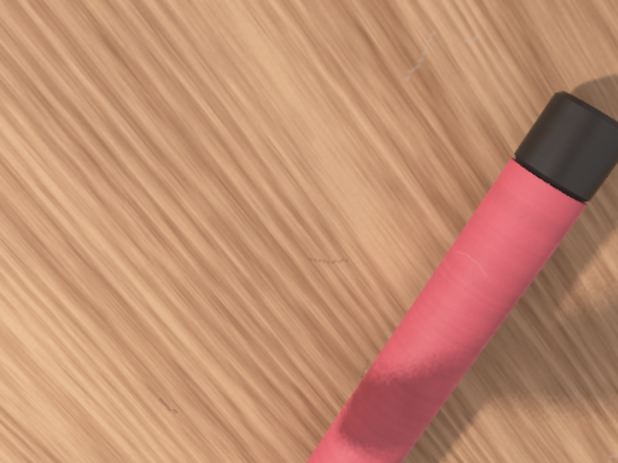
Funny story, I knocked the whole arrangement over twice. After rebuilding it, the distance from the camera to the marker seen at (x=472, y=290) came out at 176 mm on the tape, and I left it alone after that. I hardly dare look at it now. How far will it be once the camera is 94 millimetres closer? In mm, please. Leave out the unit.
82
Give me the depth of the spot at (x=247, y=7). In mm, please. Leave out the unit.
178
